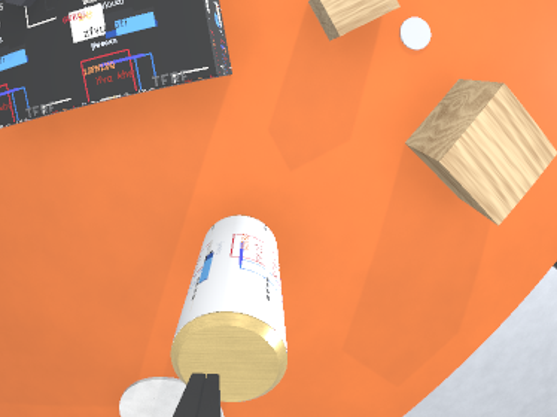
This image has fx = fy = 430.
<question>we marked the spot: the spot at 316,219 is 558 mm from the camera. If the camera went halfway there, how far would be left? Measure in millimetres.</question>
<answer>279 mm</answer>
